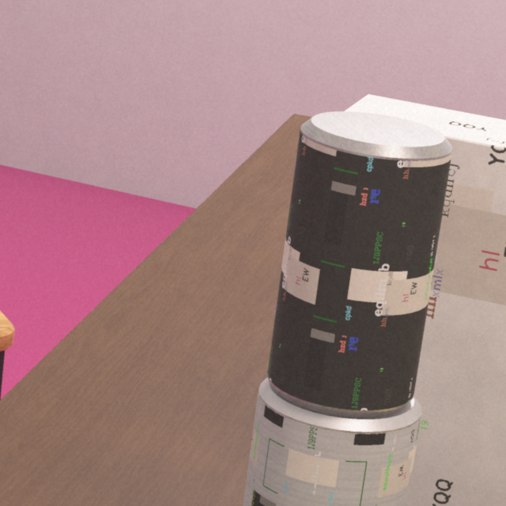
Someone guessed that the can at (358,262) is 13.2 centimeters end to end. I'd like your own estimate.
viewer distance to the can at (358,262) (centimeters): 81.8
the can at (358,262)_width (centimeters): 6.5
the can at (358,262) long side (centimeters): 13.3
